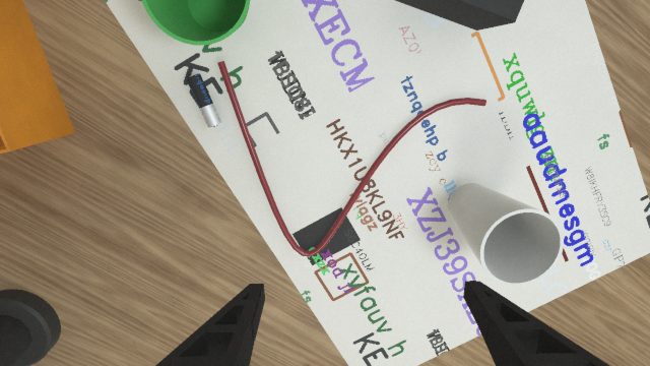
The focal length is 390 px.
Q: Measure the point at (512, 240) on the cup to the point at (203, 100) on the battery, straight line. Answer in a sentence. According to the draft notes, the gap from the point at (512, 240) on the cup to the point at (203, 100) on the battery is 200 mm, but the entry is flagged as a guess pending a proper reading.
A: In the real scene, the point at (512, 240) on the cup and the point at (203, 100) on the battery are separated by 328 mm, point to point.
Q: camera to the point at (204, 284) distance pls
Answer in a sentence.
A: The point at (204, 284) sits 445 mm from the camera.
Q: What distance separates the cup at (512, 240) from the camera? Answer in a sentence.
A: Relative to the camera, the cup at (512, 240) sits at a depth of 384 mm.
